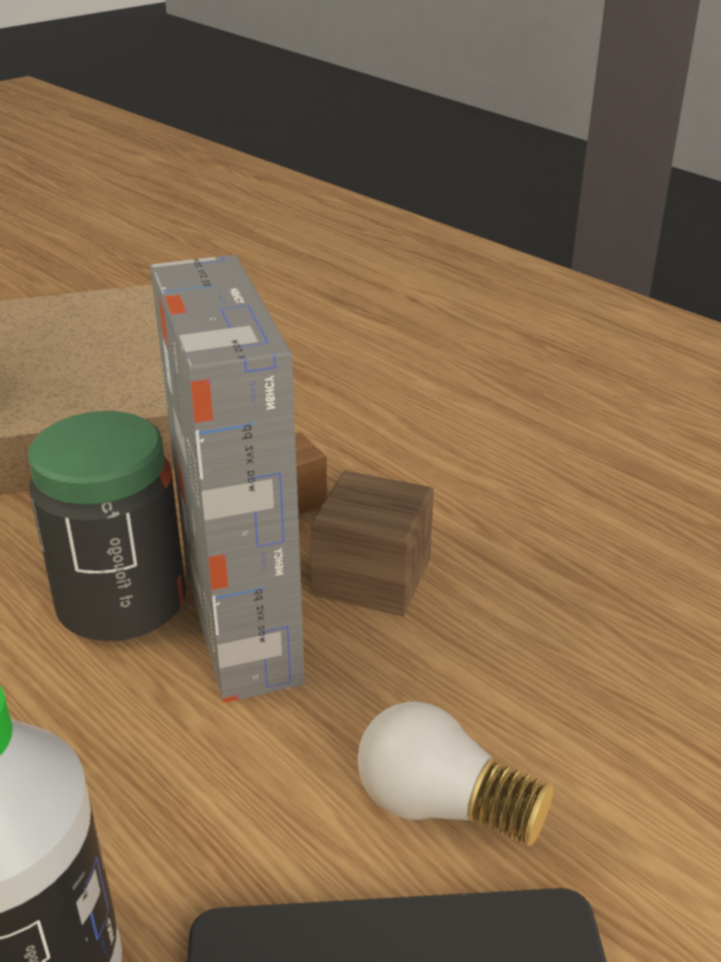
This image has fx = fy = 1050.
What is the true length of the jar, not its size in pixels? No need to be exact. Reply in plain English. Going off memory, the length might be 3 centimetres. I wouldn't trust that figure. The overall length of the jar works out to 11 centimetres.
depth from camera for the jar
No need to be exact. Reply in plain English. Along the camera's viewing axis, the jar is 47 centimetres out.
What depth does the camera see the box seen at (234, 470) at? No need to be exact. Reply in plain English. The distance between the lens and the box seen at (234, 470) is 41 centimetres.
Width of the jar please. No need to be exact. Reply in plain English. For the jar, the width is 6 centimetres.
